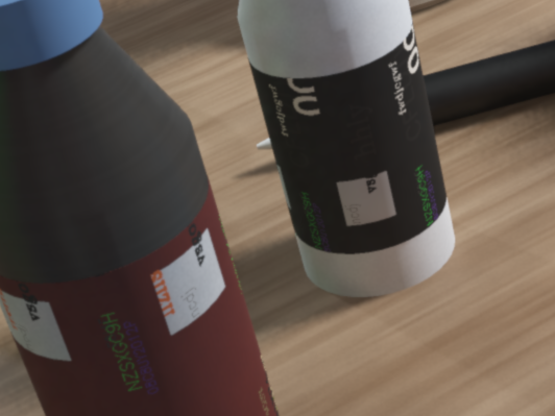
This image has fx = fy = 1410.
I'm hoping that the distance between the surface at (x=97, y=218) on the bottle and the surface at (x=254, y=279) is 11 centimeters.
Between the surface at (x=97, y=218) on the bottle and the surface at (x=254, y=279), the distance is 14.4 centimeters.
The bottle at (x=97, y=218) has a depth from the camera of 27.5 centimeters.
